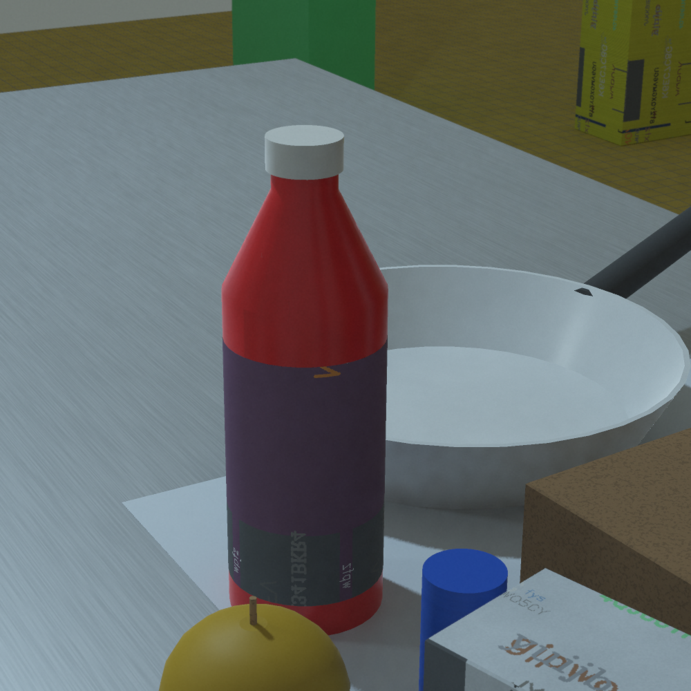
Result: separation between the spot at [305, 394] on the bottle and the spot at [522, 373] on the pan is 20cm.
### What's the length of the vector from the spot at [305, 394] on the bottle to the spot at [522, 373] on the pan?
20cm

